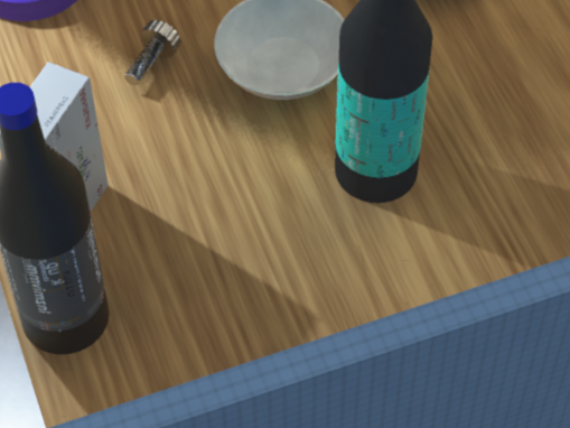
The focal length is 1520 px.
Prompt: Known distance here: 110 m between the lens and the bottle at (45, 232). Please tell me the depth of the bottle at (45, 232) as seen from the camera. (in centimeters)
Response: 110 m can't be right. It looks like about 113.7 centimetres.

